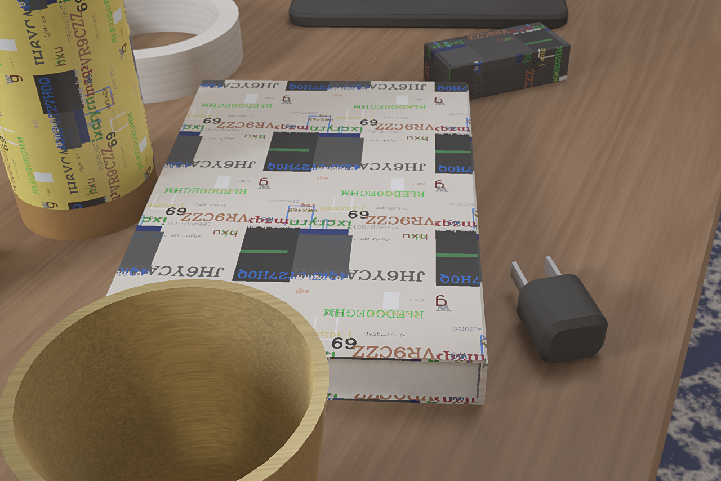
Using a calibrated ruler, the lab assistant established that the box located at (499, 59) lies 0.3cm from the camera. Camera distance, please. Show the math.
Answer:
0.3cm can't be right, so I'll go by the picture.
True size ≈ 7.3 cm
Edge pixels: (423, 76), (570, 48)
Apparent size = √((570 - 423)² + (76 - 48)²) = 150 px
Focal length ≈ 890 px
Depth = focal length × true size / apparent size = 890 × 7.3 / 150 = 43.3 cm
